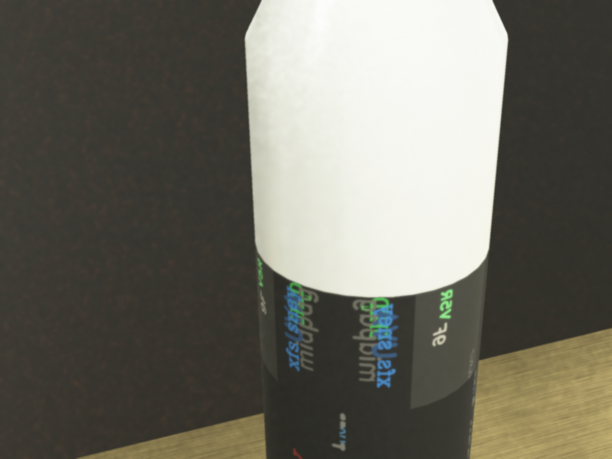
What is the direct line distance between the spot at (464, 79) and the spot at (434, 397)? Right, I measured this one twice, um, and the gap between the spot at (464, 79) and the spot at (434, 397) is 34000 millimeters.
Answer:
34000 millimeters can't be right. It looks like about 119 millimeters.
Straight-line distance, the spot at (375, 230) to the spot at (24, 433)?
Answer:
~656 millimeters.
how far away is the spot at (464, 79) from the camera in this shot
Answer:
~262 millimeters.
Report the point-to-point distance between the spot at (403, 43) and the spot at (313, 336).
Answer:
~108 millimeters.
